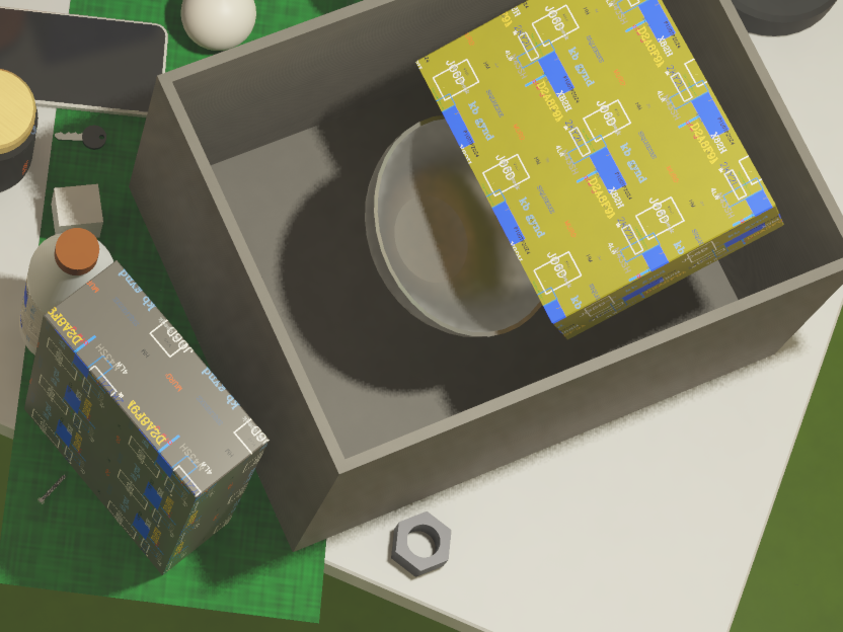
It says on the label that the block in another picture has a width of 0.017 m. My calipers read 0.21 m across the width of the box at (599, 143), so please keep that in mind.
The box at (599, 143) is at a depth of 2.6 m.
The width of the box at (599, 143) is 0.21 m.
